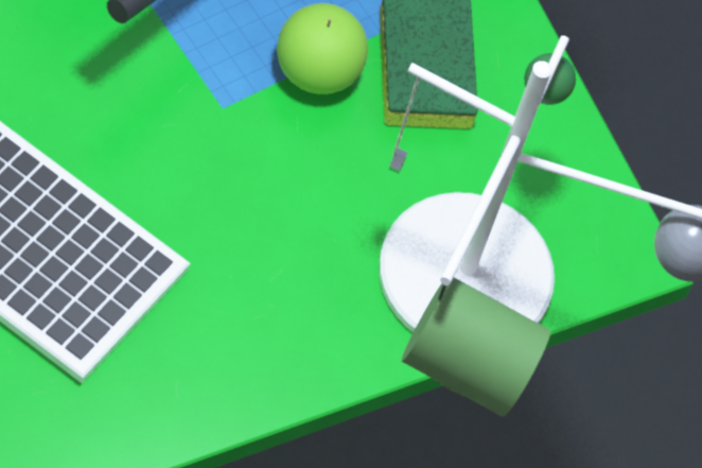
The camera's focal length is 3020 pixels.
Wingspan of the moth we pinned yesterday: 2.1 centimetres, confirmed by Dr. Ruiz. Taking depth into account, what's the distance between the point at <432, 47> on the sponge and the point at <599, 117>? Roughly 15 centimetres.
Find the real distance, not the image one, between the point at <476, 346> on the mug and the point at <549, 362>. roughly 112 centimetres
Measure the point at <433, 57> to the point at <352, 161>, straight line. About 11 centimetres.
